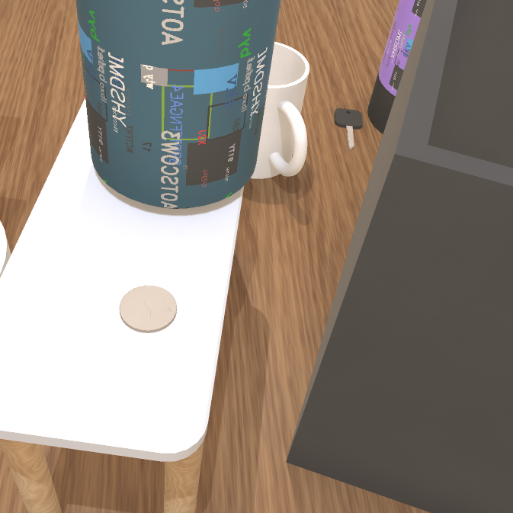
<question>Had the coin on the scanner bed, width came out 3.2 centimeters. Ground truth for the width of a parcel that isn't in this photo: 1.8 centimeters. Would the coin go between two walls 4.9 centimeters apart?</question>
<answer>yep</answer>
